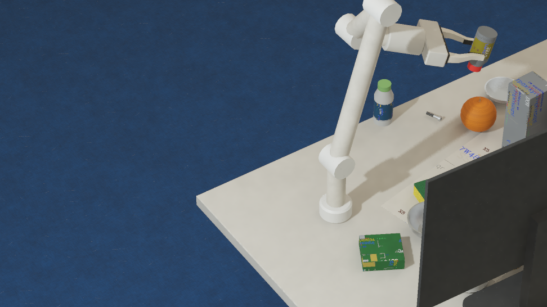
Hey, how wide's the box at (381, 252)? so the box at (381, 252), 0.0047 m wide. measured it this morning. 0.0047 m can't be right. It looks like about 0.09 m.
